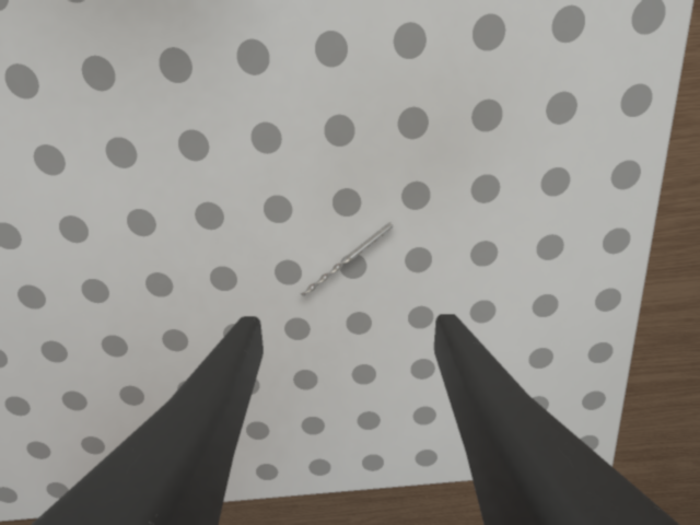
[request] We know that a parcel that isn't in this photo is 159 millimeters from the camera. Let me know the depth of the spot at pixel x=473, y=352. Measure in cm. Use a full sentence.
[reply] The spot at pixel x=473, y=352 has a depth from the camera of 12.7cm.
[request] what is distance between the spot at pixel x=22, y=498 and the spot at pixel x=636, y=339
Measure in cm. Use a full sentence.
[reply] The straight-line distance between the spot at pixel x=22, y=498 and the spot at pixel x=636, y=339 is 121.5cm.
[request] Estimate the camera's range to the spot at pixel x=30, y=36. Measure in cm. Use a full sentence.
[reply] The spot at pixel x=30, y=36 has a depth from the camera of 19.6cm.
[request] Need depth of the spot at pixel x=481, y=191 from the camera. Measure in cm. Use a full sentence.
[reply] The spot at pixel x=481, y=191 sits 22.7cm from the camera.
